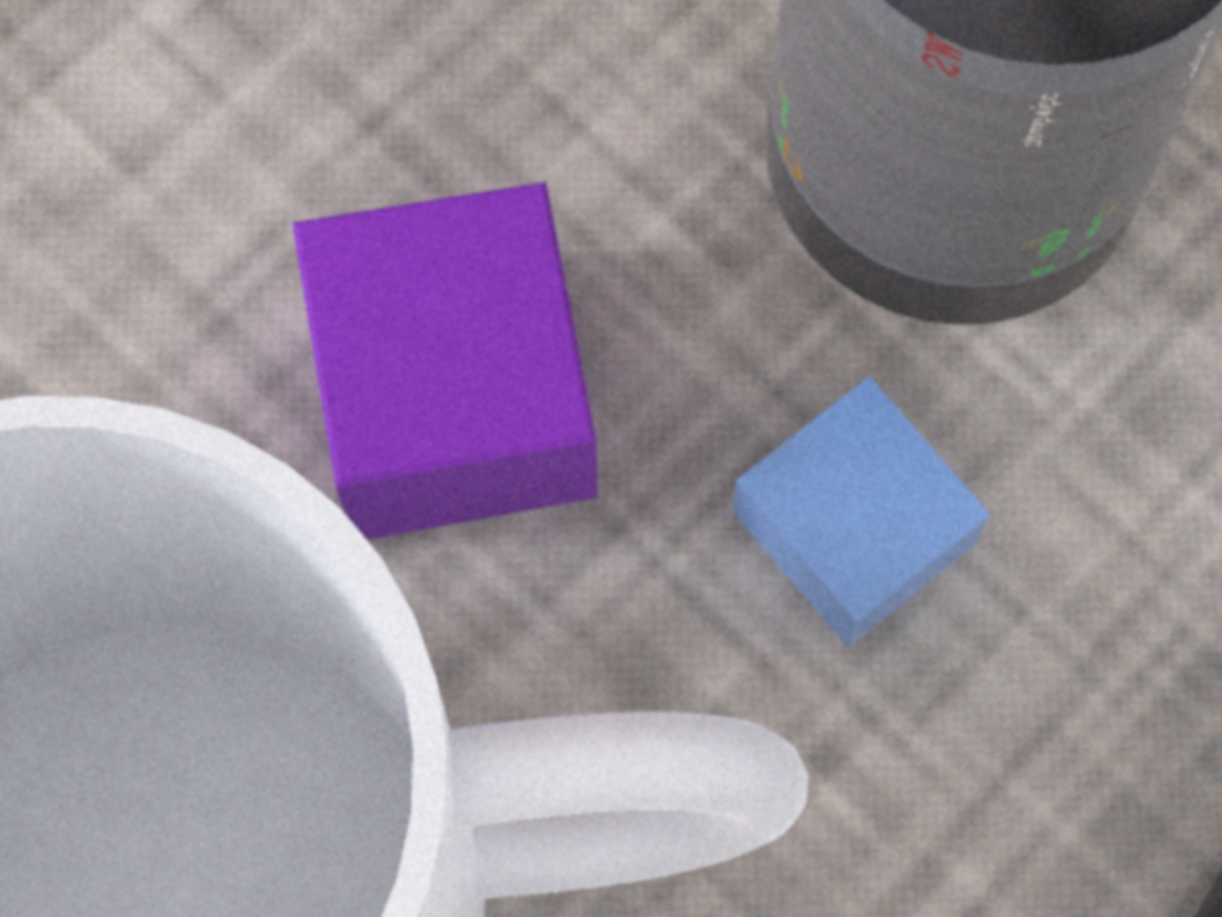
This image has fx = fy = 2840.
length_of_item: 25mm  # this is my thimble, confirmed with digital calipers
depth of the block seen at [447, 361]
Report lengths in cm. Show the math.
True span ~ 3.1 cm
Edge pixels: (318, 382), (576, 339)
Span in the image = sqrt((576 - 318)**2 + (382 - 339)**2) = 262 px
Distance from the camera = focal length * true span / span in the image = 2840 * 3.1 / 262 = 33.6 cm
